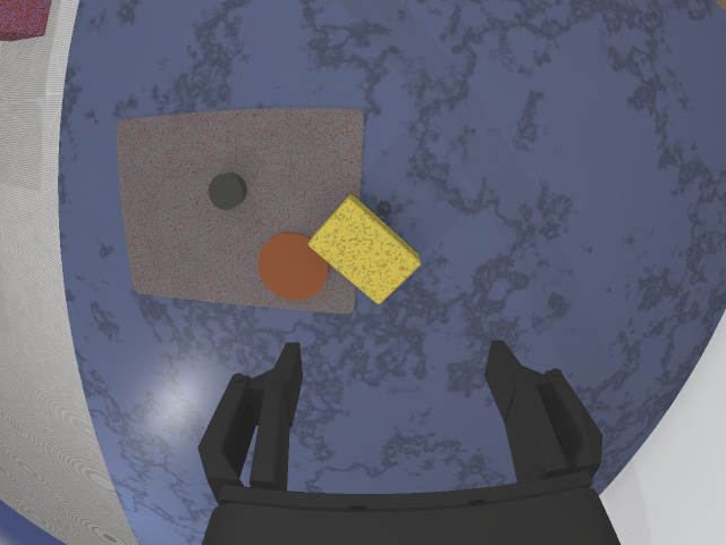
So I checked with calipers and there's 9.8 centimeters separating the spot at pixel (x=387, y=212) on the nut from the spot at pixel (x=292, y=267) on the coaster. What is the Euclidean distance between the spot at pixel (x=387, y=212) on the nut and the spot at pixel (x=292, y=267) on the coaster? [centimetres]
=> 9.8 centimeters.
